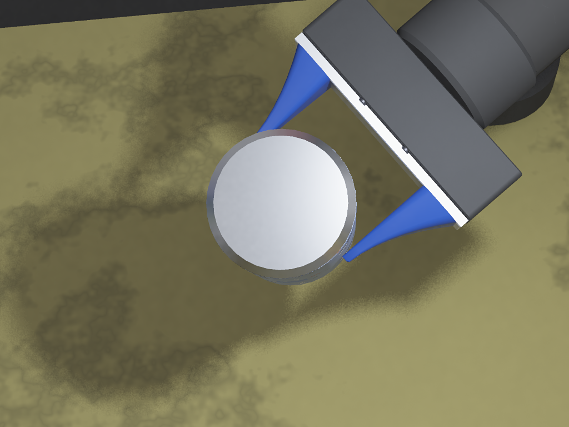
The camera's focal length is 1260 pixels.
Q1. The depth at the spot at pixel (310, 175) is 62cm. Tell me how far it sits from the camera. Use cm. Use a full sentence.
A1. The spot at pixel (310, 175) sits 62cm from the camera.

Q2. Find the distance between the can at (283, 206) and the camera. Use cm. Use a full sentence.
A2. In camera coordinates, the can at (283, 206) has a depth of 61.9cm.

